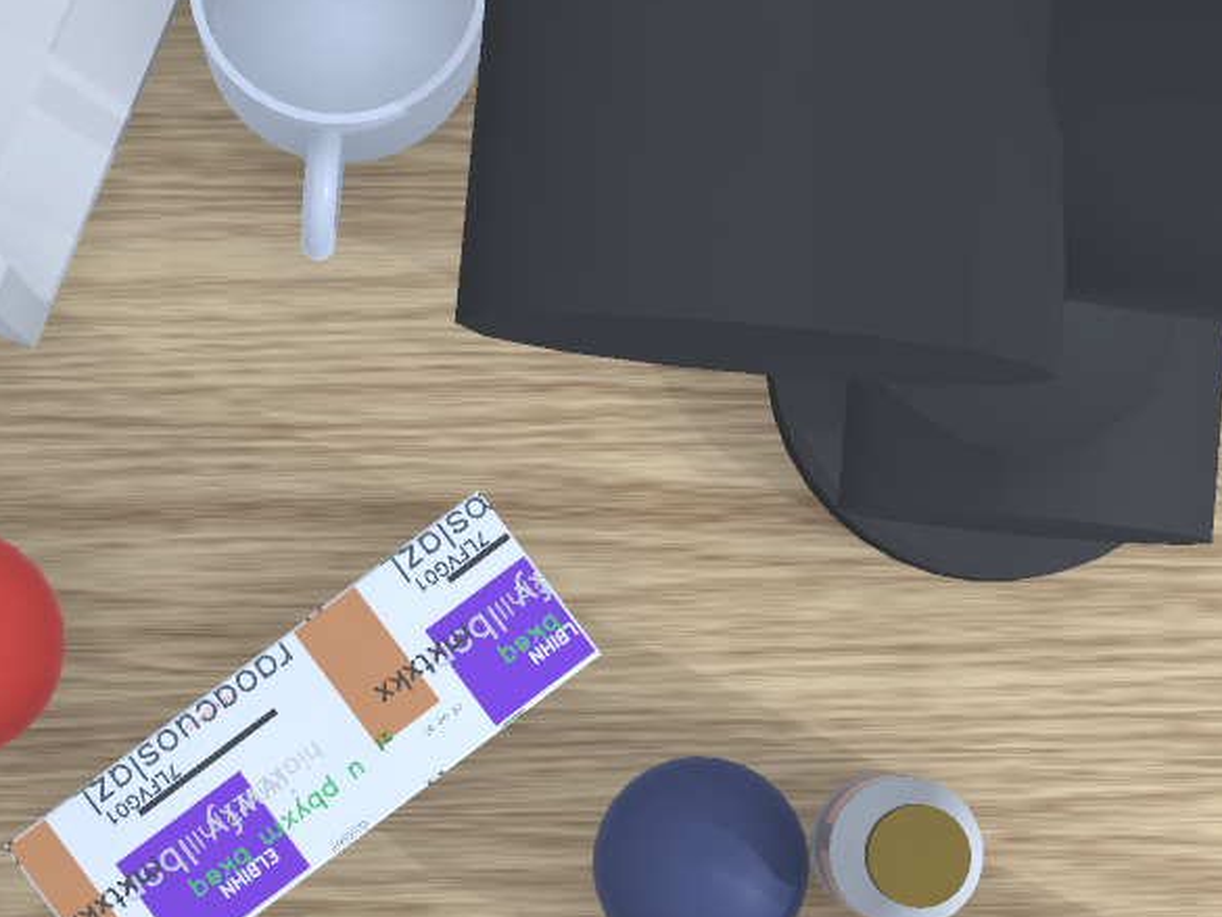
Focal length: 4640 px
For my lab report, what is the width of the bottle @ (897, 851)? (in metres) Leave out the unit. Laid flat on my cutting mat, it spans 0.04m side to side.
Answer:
0.04
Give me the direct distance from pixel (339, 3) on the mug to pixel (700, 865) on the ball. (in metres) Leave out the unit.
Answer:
0.27
